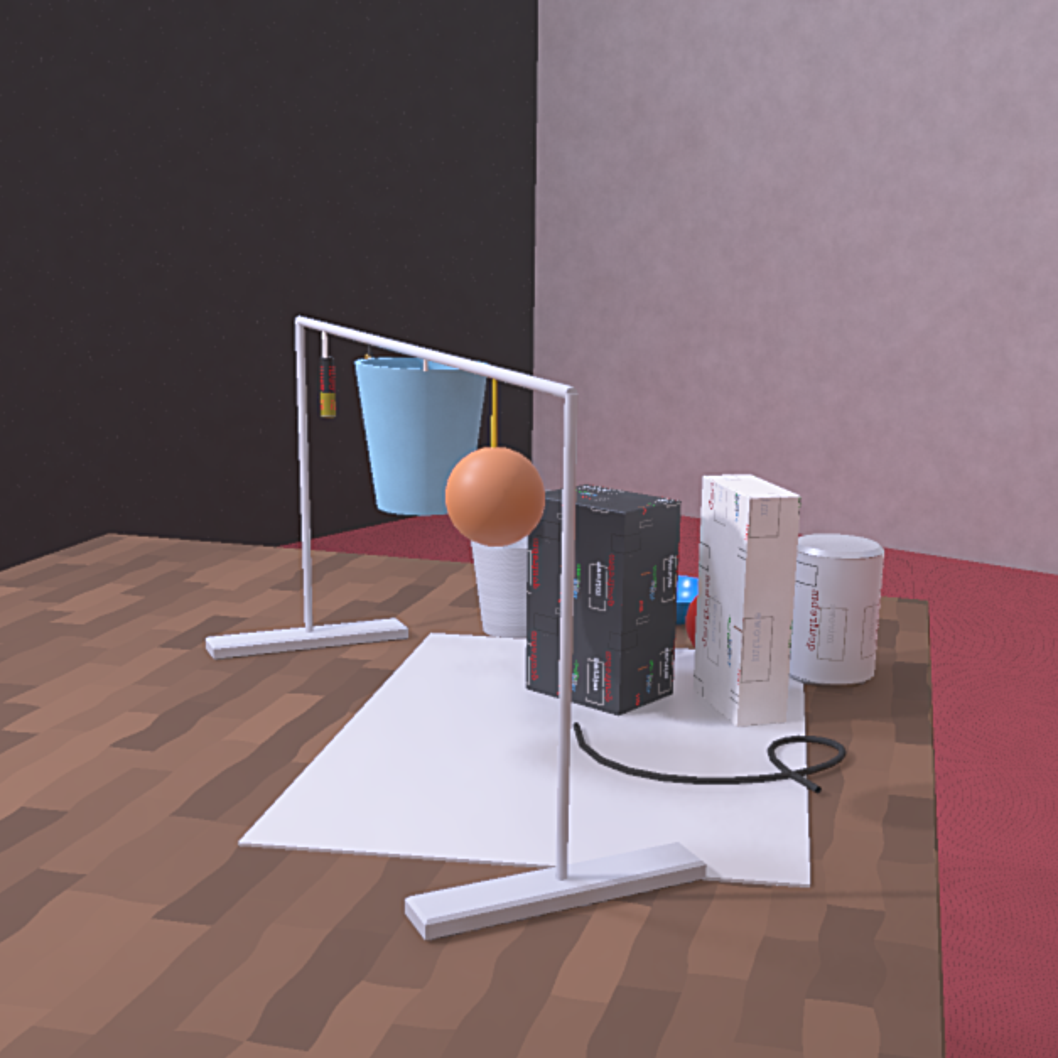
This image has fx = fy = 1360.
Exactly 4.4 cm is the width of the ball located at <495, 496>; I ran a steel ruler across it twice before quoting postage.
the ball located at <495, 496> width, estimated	4.4 cm
